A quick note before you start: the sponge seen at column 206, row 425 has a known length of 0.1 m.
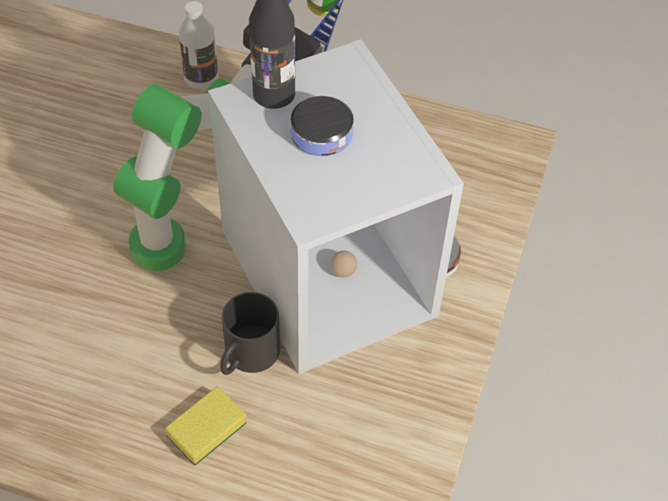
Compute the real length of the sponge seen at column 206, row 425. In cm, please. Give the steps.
Physical size ≈ 10.0 cm (given)
No estimate is needed, so the answer is 10.0 cm.
